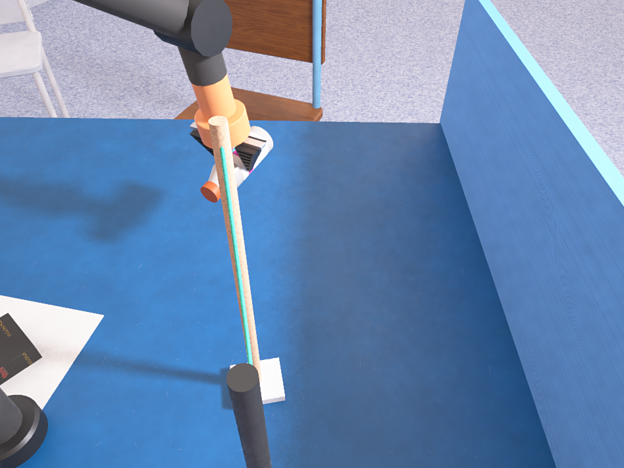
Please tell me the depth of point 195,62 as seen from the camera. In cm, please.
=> 56.1
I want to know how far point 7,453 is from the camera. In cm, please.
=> 54.1
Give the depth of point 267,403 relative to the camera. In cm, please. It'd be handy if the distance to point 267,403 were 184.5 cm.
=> 62
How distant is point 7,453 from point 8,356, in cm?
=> 14.3
